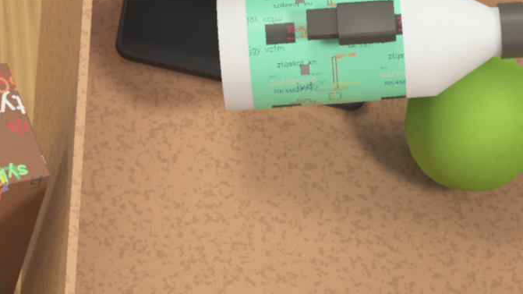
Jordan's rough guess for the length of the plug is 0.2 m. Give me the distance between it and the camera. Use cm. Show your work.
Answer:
Real size ~ 4.5 cm
Endpoints: (307, 26), (394, 20)
Apparent size = sqrt((394 - 307)**2 + (26 - 20)**2) = 87 px
Focal length ~ 2640 px
Distance = focal length * real size / apparent size = 2640 * 4.5 / 87 = 136.6 cm
